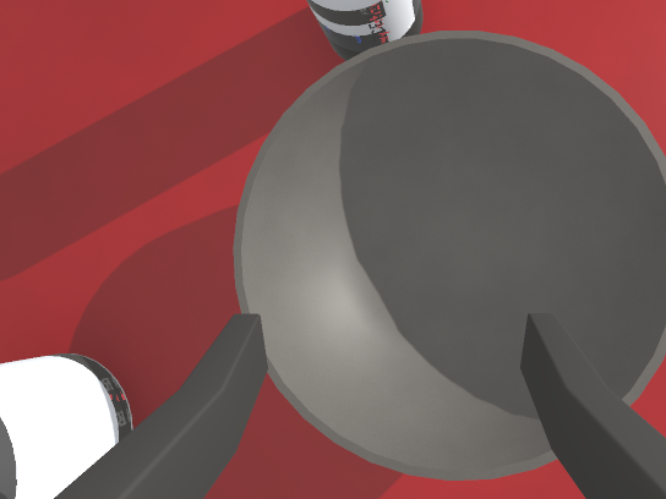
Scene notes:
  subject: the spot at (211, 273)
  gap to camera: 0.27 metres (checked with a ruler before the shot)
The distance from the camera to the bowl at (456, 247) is 0.23 metres.
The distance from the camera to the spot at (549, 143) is 0.2 metres.
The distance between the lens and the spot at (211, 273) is 0.27 metres.
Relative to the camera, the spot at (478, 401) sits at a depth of 0.2 metres.
